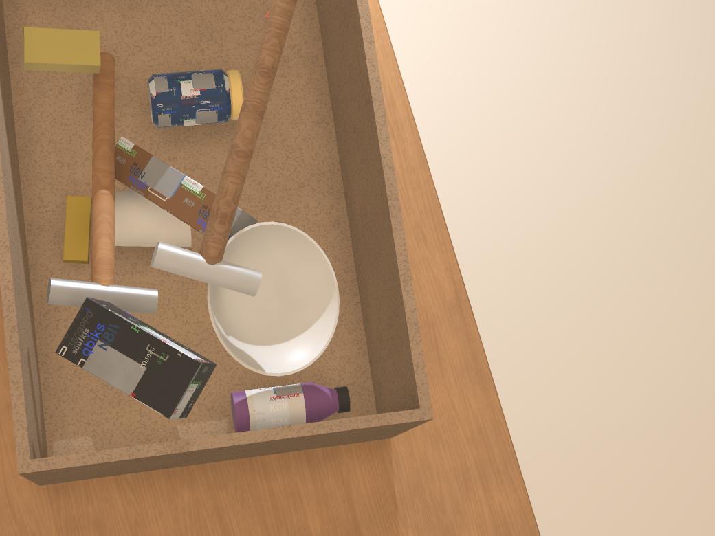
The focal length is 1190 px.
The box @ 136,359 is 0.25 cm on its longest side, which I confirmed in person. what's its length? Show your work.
0.25 cm can't be right, so I'll go by the picture.
Distance from the camera ≈ 115.9 cm
Opposite edges: (72, 322), (199, 395)
Apparent span = sqrt((199 - 72)^2 + (395 - 322)^2) = 146 px
Actual span = distance from the camera * apparent span / focal length = 115.9 * 146 / 1190 = 14.2 cm
